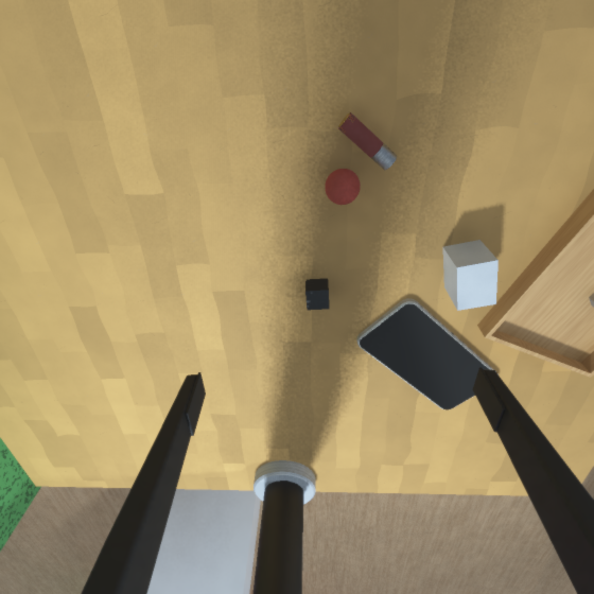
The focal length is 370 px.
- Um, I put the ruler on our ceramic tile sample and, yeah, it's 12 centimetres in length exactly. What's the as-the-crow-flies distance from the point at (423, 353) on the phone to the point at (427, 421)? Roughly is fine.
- 12 centimetres.
